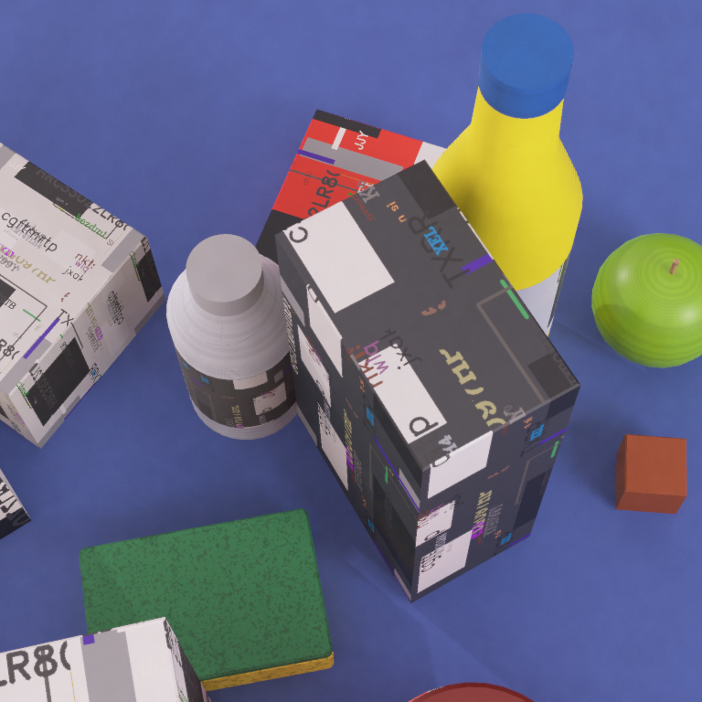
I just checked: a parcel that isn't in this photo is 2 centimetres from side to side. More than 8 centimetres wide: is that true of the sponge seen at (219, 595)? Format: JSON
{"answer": false}
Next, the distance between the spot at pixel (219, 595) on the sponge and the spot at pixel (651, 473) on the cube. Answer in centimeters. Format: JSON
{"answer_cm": 19}
